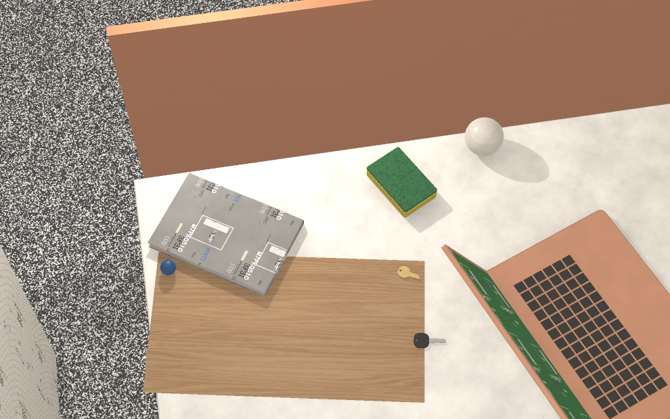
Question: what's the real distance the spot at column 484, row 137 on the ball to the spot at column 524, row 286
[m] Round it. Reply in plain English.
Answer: Close to 0.3m.

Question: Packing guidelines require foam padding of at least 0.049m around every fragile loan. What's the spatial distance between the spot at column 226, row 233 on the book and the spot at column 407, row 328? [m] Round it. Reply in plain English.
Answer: They're about 0.3m apart.

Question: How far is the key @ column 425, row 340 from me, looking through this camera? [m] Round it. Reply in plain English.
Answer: About 2m from the camera.

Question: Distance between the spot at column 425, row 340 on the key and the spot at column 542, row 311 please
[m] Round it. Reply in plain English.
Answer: Somewhere around 0.2m.

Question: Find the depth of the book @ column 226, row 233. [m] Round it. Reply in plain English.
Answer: Close to 2.1m.

